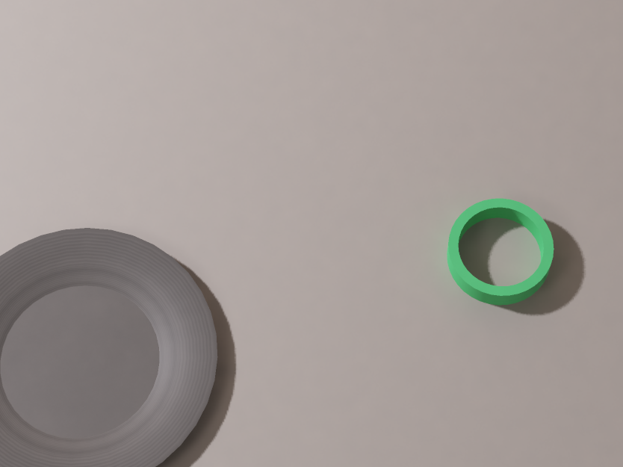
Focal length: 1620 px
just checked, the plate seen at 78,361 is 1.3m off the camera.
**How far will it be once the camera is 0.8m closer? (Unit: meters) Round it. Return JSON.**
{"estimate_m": 0.5}

